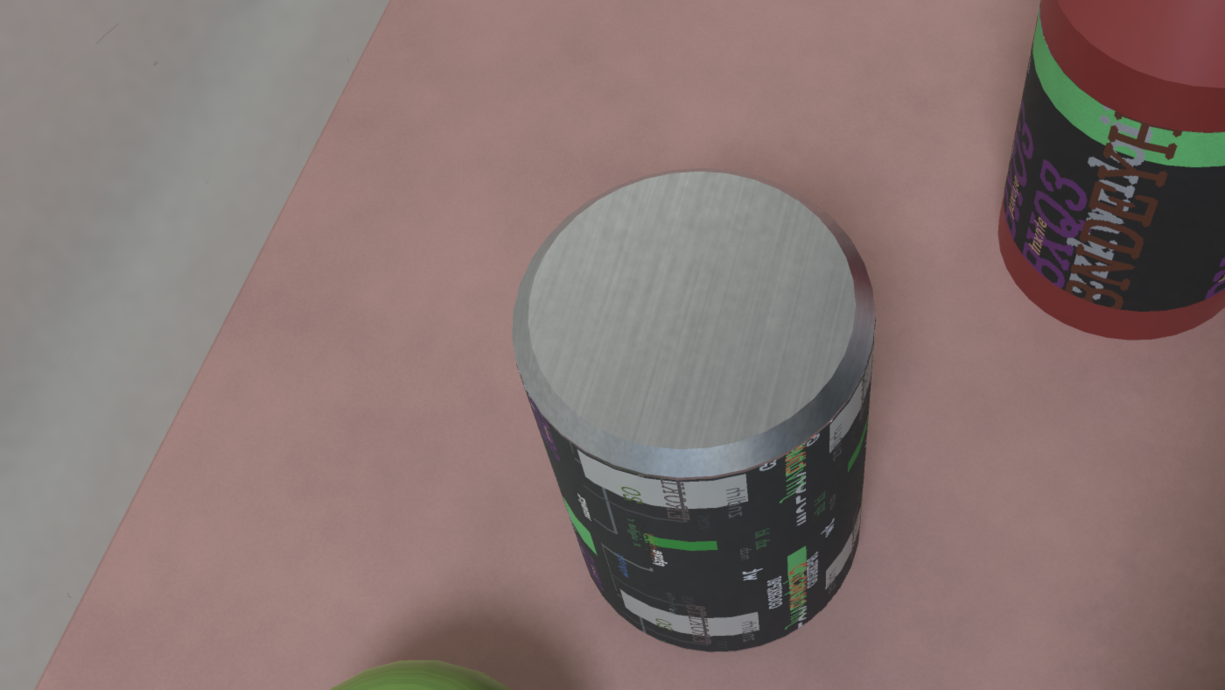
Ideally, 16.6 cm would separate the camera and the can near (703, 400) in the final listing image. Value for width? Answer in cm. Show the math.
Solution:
Depth ≈ 29.2 cm
Endpoints: (528, 396), (867, 422)
Apparent size = √((867 - 528)² + (422 - 396)²) = 340 px
Focal length ≈ 1440 px
Real size = depth · apparent size / focal length = 29.2 · 340 / 1440 = 6.9 cm
